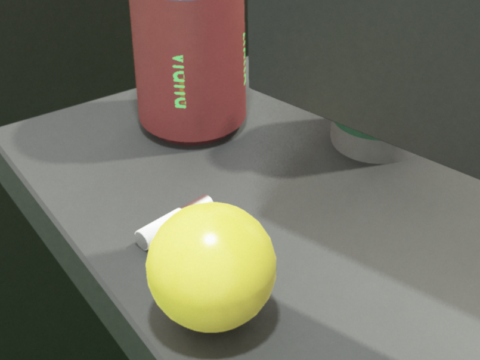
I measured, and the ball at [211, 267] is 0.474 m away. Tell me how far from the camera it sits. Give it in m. 0.474 m
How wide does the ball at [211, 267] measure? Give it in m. 0.058 m
